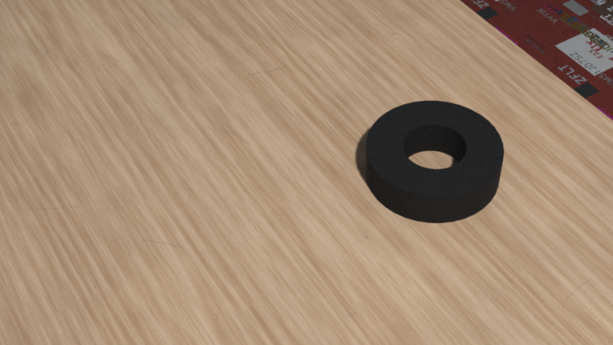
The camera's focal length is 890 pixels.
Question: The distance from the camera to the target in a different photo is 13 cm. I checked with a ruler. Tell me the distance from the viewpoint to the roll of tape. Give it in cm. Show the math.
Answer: Real size ≈ 6.7 cm
Opposite edges: (366, 160), (502, 163)
Apparent size = √((502 - 366)² + (163 - 160)²) = 136 px
Distance = focal length × real size / apparent size = 890 × 6.7 / 136 = 43.8 cm
